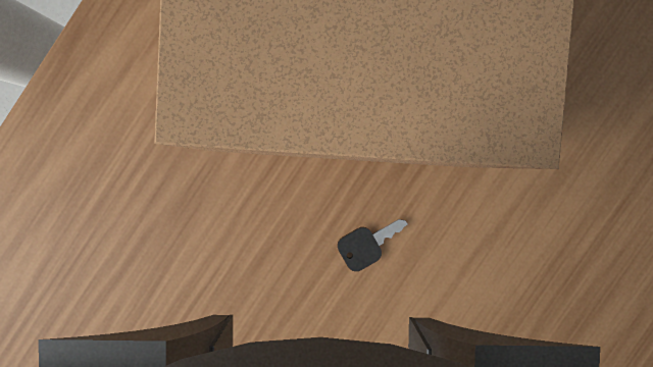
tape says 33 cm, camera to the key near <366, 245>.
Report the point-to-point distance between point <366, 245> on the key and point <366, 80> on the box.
16.6 cm
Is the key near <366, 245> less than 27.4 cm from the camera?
nope
